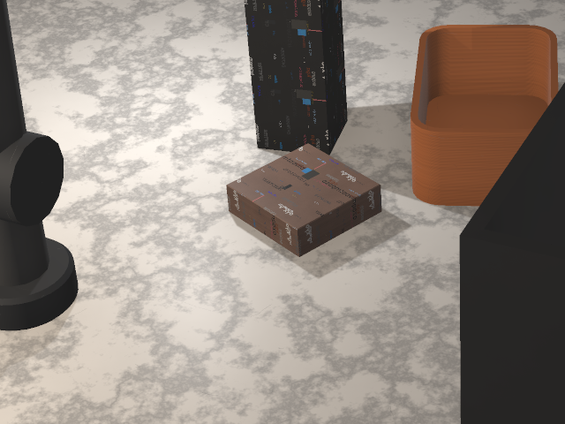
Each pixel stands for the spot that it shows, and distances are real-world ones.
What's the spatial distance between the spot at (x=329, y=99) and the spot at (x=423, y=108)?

Just about 92 mm.

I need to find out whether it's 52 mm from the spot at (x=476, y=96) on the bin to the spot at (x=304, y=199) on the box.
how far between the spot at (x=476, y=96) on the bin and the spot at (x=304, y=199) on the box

About 278 mm, straight-line.

